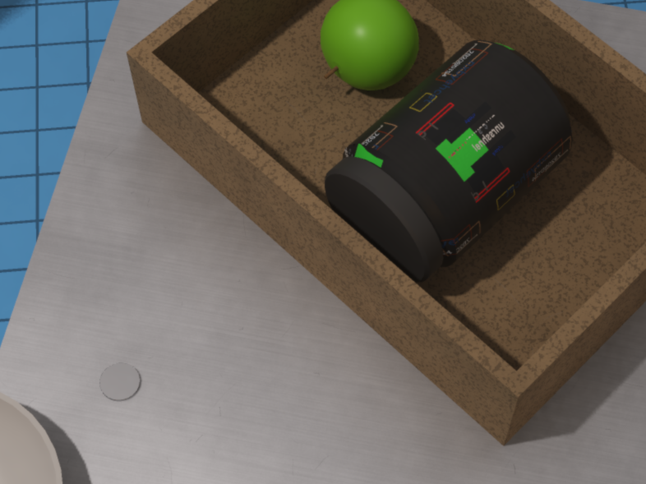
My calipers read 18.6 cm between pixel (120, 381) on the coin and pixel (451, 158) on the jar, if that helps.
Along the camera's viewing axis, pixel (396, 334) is 67.5 cm out.
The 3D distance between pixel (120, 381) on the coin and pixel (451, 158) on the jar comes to 18.6 cm.
